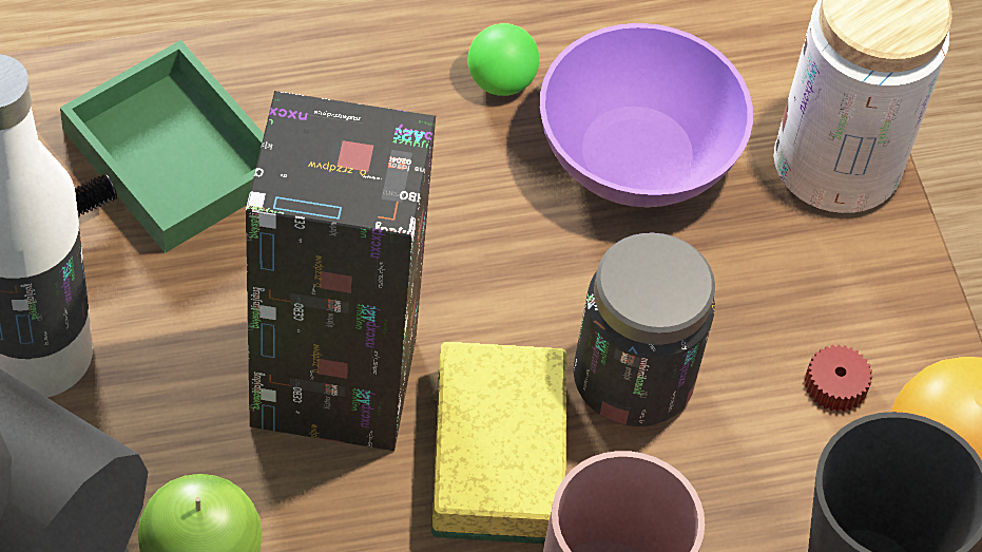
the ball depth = 1.4 m
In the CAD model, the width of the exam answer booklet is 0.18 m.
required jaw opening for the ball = 0.04 m
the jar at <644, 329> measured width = 0.06 m
